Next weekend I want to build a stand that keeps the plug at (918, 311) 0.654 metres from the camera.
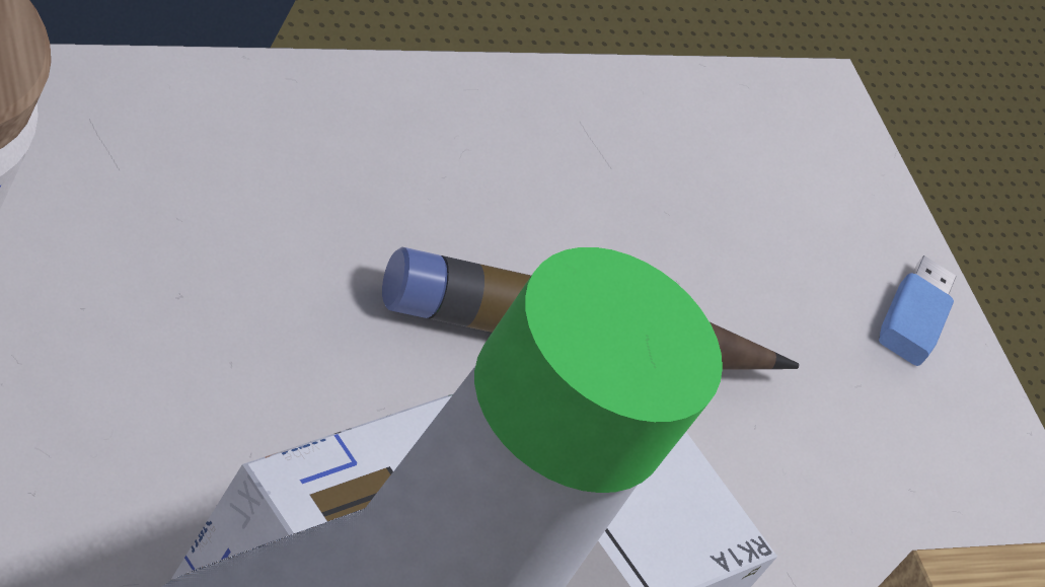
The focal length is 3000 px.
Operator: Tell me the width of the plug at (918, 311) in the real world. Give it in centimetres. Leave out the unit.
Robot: 1.7
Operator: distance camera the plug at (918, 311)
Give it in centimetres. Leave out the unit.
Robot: 90.1
